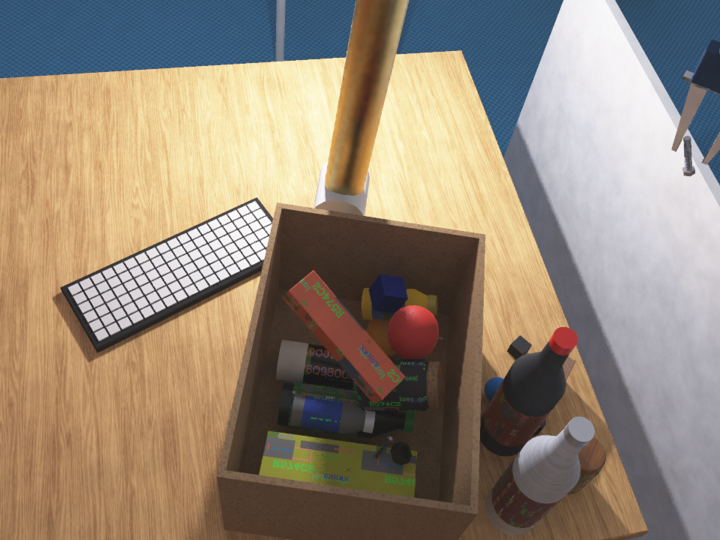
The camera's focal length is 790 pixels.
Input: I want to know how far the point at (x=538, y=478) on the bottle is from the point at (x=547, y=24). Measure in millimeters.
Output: roughly 2424 mm
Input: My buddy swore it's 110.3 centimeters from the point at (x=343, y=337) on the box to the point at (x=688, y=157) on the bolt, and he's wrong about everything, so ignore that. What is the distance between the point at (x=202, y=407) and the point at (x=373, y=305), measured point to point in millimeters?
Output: roughly 297 mm
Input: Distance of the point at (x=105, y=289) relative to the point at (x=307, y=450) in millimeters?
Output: roughly 437 mm
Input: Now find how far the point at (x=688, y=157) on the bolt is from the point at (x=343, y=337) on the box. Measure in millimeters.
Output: roughly 533 mm
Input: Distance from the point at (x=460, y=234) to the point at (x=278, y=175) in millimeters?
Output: roughly 440 mm
